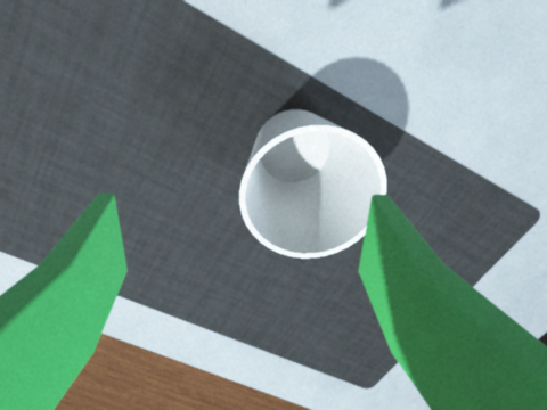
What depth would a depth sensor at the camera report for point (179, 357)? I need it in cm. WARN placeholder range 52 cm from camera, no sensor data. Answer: That's 39.6 cm.
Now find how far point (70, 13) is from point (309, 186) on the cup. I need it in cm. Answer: 19.9 cm or so.
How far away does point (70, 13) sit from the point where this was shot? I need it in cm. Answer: I'd estimate 24.9 cm.
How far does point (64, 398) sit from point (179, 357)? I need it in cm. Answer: Around 170.9 cm, point to point.
